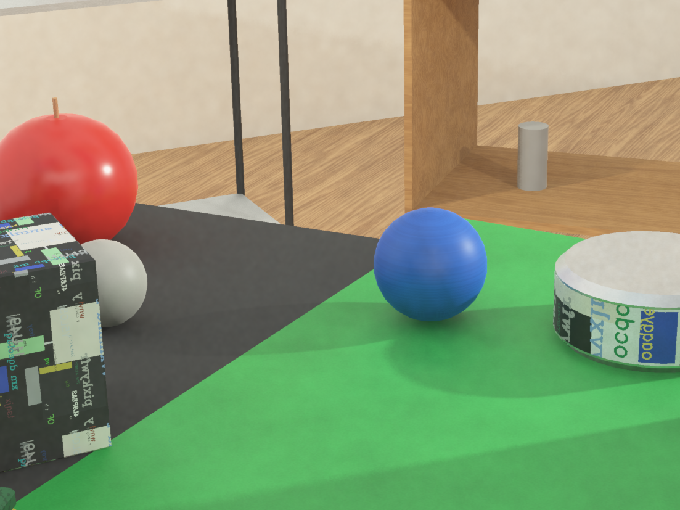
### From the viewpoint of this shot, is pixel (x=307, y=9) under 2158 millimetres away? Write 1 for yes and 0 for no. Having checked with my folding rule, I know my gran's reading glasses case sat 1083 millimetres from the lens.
0

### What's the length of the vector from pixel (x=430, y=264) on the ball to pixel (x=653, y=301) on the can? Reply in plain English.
That's roughly 97 millimetres.

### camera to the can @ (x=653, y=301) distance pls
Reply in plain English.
588 millimetres or so.

